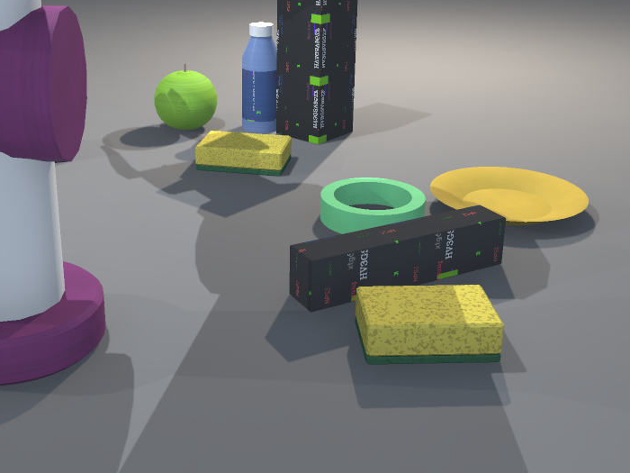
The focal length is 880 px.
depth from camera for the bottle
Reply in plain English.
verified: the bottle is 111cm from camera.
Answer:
111cm.
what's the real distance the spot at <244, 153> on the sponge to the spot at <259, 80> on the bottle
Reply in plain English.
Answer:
I get 16.2cm.
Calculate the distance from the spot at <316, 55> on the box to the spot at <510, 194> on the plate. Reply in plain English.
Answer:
I get 28.7cm.
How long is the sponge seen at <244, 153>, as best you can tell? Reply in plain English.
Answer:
10.7cm.
